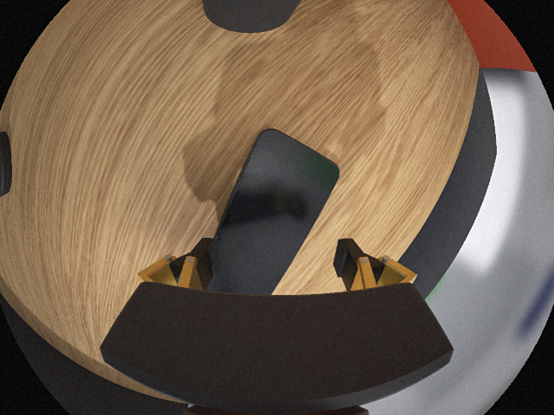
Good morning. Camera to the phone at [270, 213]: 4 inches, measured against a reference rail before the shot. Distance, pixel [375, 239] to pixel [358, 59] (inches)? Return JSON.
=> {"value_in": 6}
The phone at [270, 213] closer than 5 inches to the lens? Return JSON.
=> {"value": true}
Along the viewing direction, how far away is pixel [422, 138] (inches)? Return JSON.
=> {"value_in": 5}
